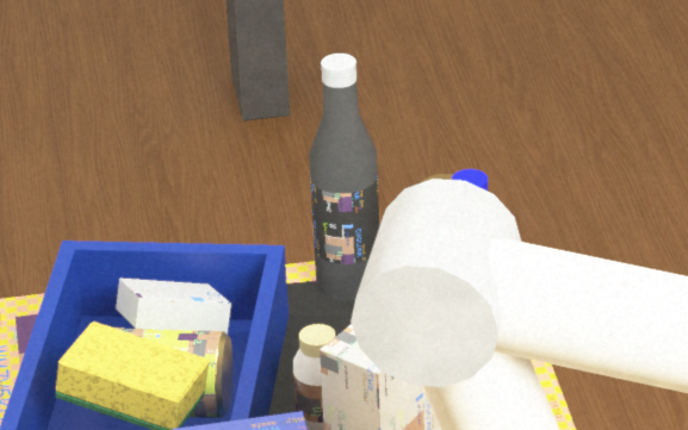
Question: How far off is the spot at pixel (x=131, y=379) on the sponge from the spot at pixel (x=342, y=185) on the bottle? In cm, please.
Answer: around 30 centimetres

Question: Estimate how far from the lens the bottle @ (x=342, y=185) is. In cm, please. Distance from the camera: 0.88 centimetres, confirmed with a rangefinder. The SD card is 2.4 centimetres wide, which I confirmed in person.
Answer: I think there's been a mix-up: it looks like 232 centimetres, not 0.88 centimetres.

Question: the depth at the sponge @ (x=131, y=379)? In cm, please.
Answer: around 213 centimetres

